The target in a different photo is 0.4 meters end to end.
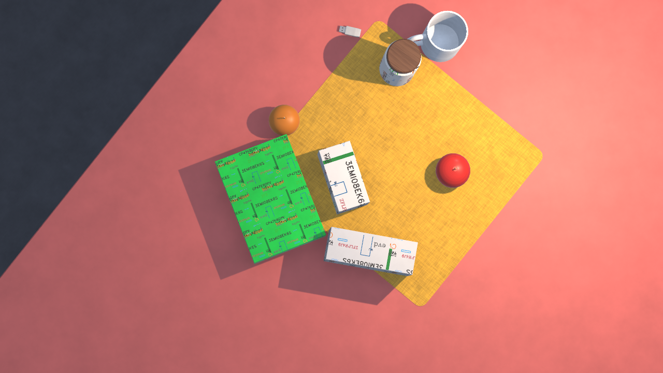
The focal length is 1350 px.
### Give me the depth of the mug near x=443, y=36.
2.7 meters

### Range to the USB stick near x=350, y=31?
2.7 meters

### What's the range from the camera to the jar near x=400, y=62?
2.5 meters

